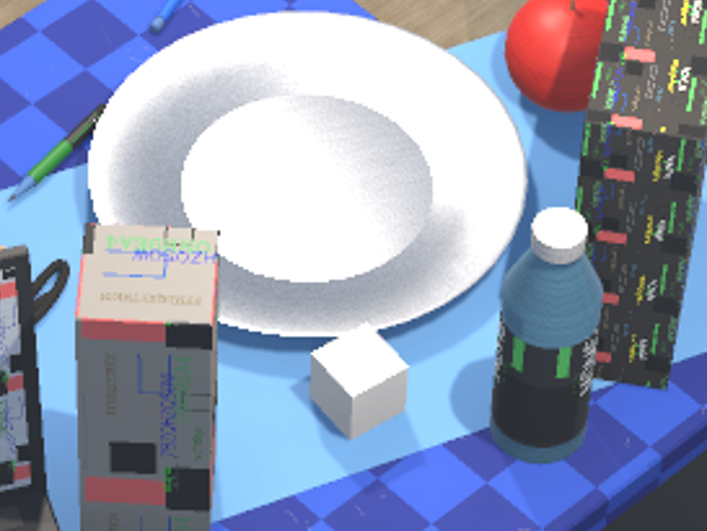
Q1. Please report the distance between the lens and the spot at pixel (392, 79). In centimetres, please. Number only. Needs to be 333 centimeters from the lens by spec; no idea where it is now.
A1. 252

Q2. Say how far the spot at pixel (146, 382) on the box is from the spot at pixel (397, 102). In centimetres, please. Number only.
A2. 39

